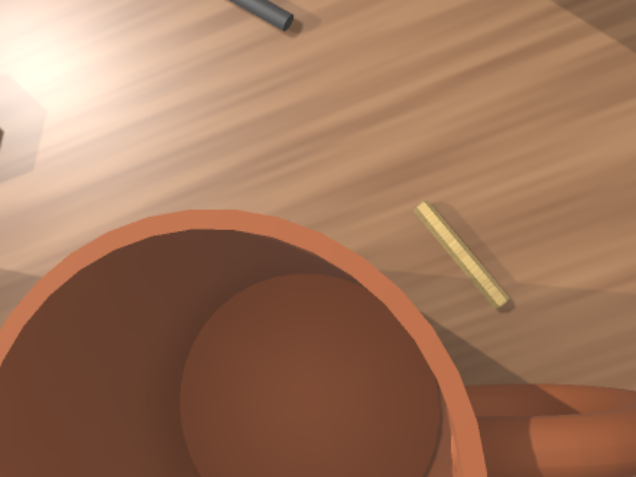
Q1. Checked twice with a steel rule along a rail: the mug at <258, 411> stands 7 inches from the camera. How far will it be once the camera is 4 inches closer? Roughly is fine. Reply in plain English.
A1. Going by the figure you gave, it's 3 inches.

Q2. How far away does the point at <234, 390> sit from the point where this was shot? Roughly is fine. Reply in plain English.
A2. The depth is 7 inches.

